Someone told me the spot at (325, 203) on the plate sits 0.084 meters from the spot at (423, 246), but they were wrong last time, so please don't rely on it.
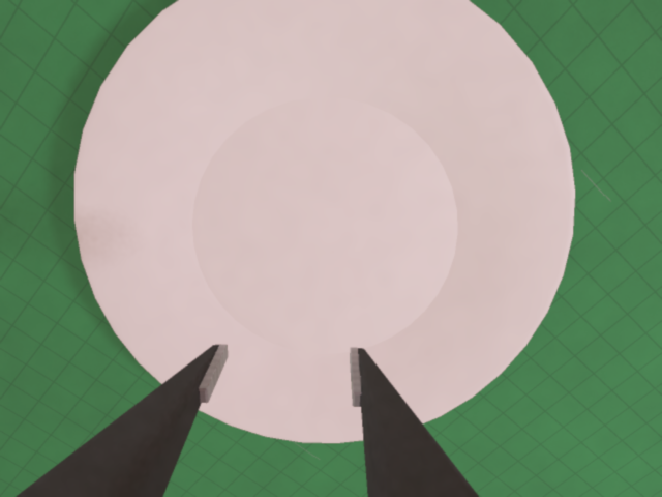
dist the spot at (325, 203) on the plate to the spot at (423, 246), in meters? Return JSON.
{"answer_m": 0.063}
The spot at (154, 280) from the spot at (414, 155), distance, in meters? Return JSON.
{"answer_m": 0.165}
